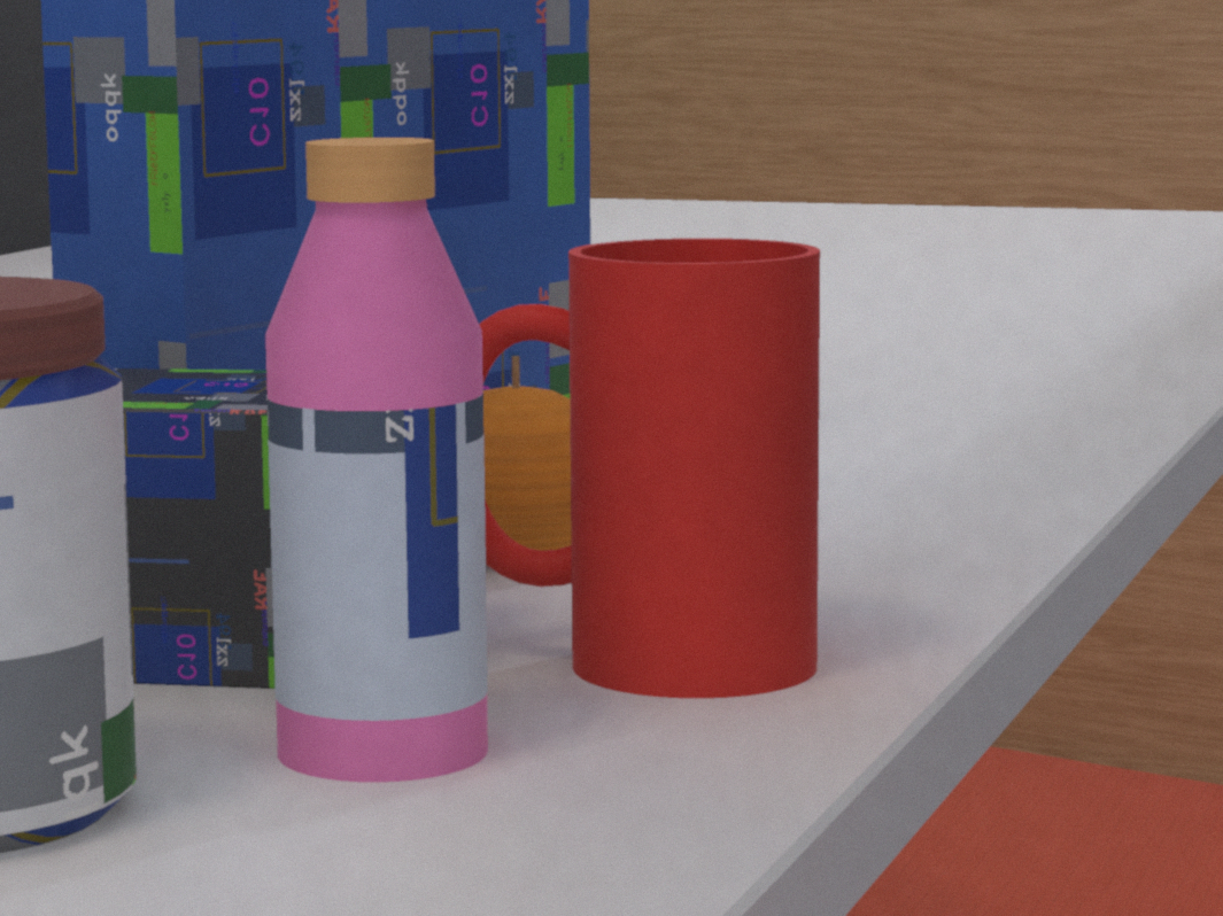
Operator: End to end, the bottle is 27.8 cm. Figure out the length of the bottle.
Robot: 27.8 cm end to end.
